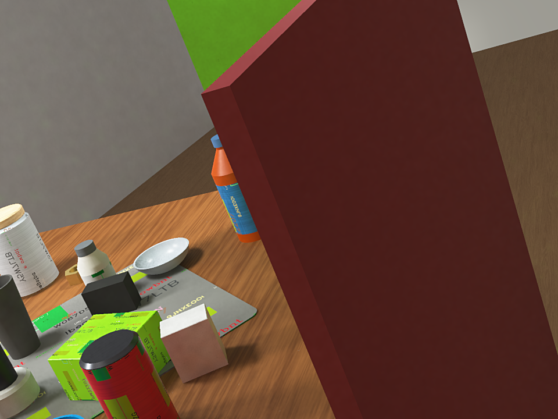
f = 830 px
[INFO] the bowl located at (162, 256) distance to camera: 134 centimetres
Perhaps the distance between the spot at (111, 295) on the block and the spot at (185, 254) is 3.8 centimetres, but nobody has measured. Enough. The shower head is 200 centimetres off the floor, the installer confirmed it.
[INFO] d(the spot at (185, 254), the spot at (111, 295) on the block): 14.1 centimetres
